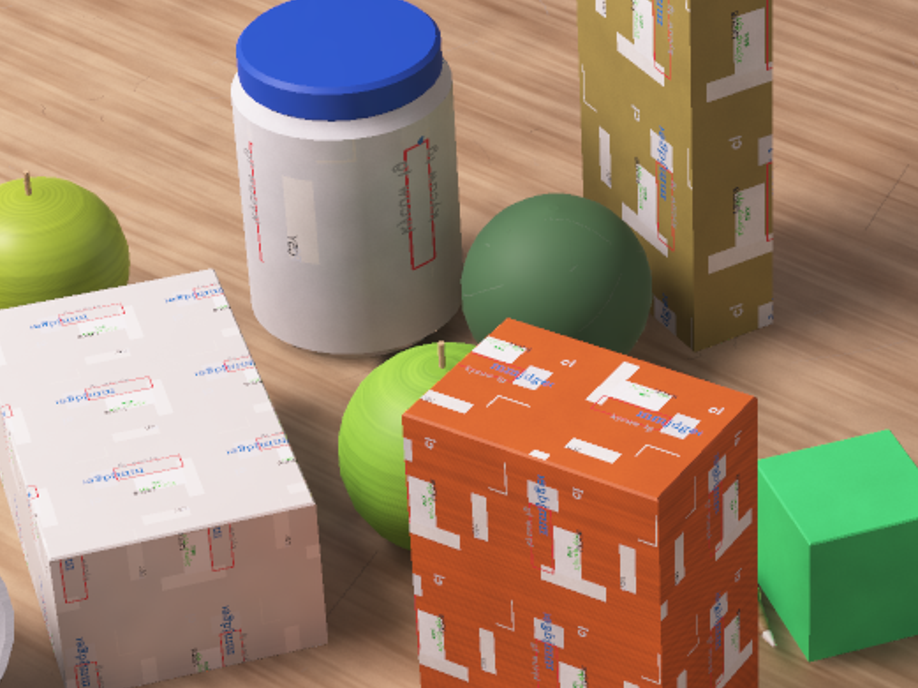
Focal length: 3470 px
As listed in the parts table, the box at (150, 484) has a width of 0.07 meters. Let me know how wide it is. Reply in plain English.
0.07 meters wide.
